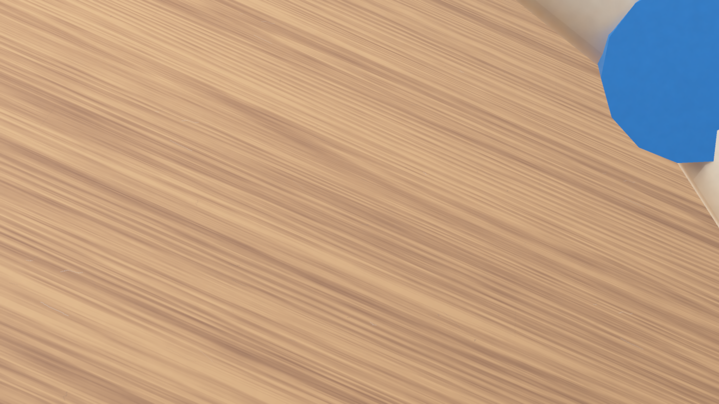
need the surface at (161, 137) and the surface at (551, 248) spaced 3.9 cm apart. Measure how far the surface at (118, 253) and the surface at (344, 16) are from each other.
72.9 cm
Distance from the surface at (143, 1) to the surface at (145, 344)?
62.9 cm
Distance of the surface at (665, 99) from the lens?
74.4 cm
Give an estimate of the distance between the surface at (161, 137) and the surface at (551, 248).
30.5 cm
